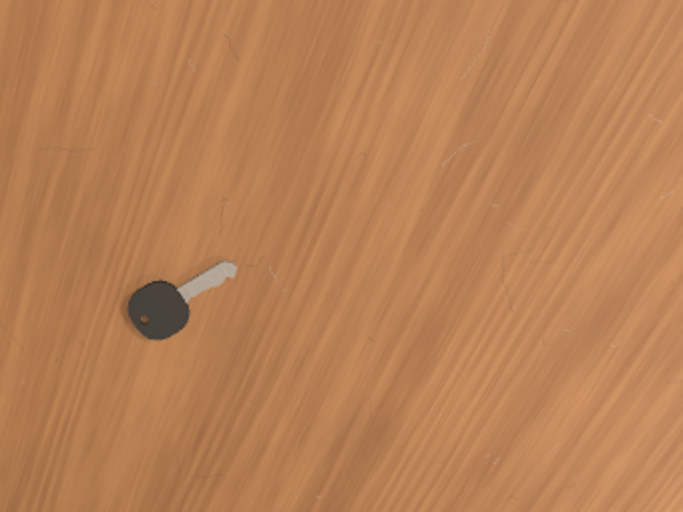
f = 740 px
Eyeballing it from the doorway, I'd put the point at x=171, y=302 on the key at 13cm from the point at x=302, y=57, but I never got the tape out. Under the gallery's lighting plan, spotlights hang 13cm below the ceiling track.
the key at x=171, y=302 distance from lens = 30.4cm
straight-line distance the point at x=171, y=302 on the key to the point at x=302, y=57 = 10.8cm
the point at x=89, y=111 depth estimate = 28cm
